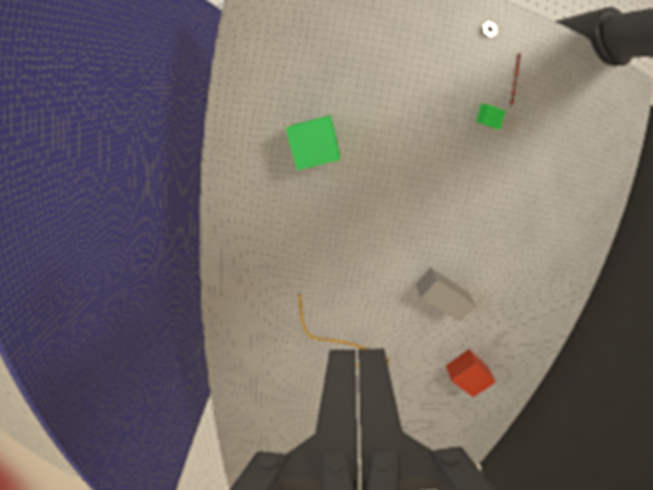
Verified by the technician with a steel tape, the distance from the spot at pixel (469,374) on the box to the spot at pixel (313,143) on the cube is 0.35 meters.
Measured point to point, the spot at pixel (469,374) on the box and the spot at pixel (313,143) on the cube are 0.35 meters apart.
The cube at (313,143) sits 0.278 meters from the camera.
